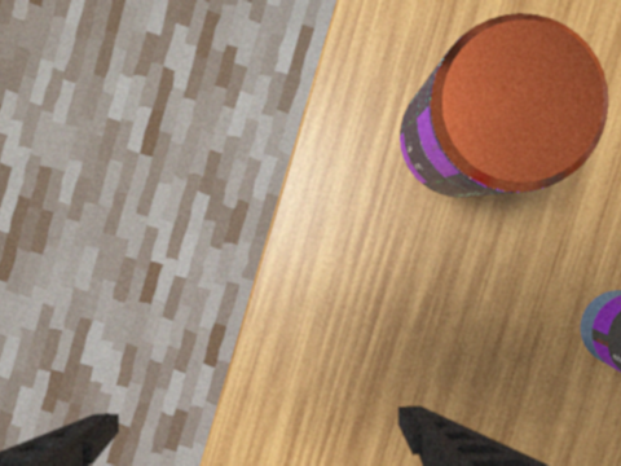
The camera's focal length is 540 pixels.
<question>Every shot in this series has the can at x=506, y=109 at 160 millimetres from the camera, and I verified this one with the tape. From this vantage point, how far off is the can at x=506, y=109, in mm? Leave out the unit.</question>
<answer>160</answer>
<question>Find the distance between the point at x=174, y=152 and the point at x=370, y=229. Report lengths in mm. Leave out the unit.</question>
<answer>746</answer>
